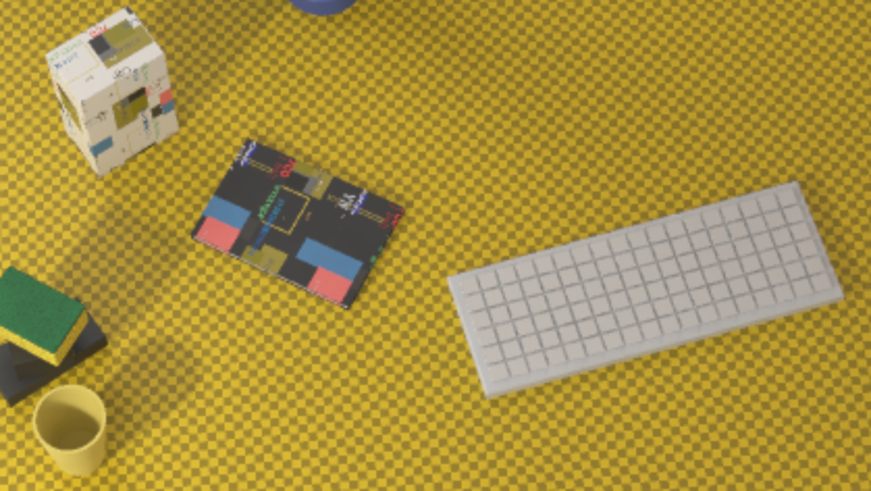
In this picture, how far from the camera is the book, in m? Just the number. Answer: 3.03
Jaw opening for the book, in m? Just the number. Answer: 0.12
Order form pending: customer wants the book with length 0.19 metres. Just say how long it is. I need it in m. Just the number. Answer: 0.18
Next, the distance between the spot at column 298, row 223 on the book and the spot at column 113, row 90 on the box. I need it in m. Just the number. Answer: 0.23
